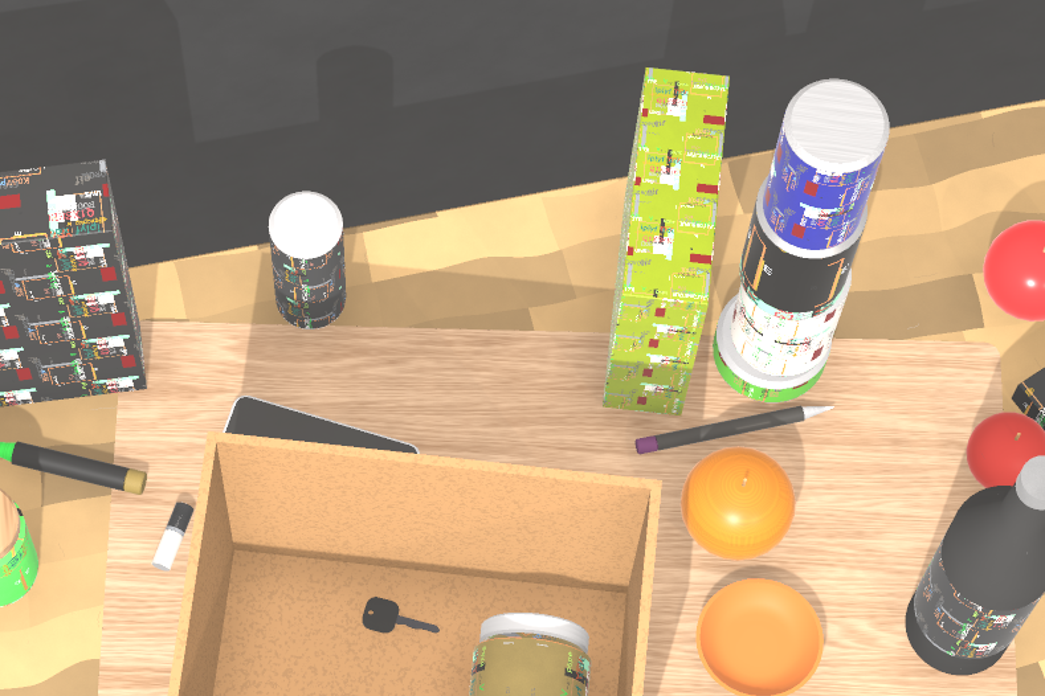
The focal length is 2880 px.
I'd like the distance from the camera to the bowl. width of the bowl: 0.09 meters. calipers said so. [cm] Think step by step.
Real size ≈ 9.0 cm (as stated)
Edge pixels: (714, 594), (803, 683)
Size in pixels = √((803 - 714)² + (683 - 594)²) = 126 px
Depth = focal length × real size / size in pixels = 2880 × 9.0 / 126 = 205.7 cm
